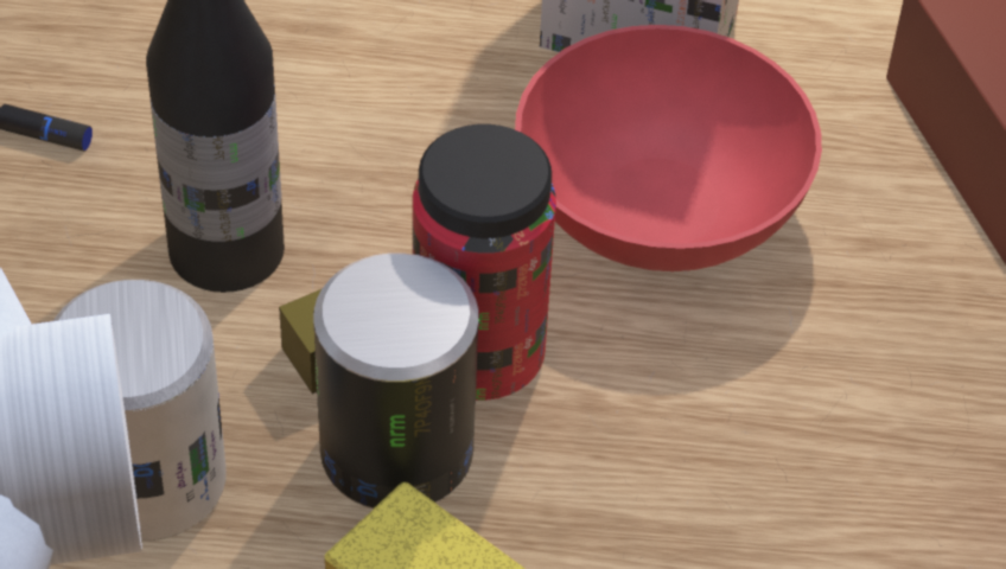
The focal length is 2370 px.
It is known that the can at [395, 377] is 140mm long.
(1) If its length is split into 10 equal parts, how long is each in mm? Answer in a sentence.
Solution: It works out to 14mm.
